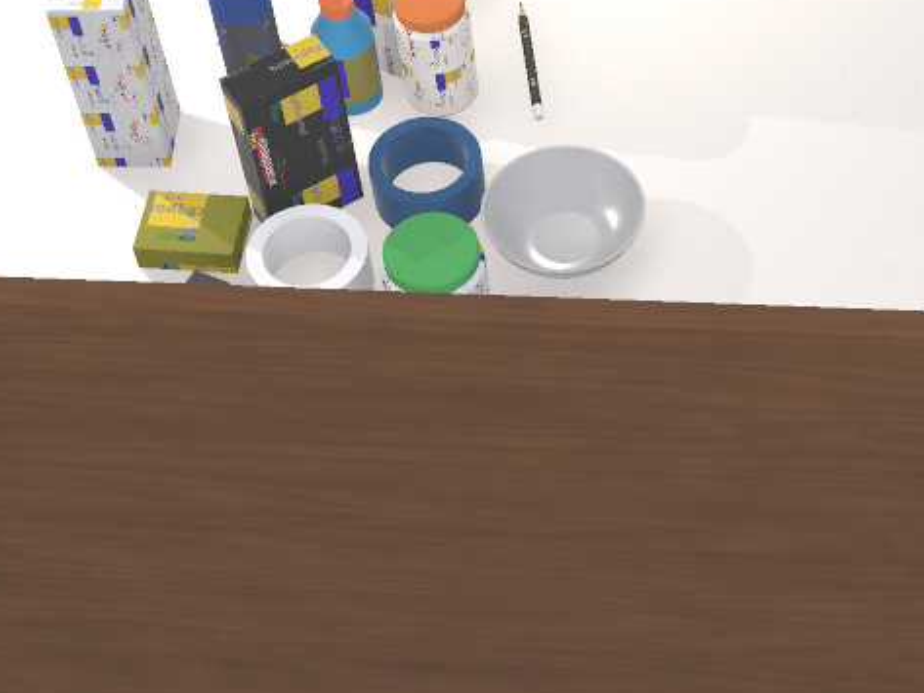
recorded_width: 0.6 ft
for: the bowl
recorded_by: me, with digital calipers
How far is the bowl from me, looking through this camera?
8.3 ft
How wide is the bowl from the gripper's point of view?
0.6 ft
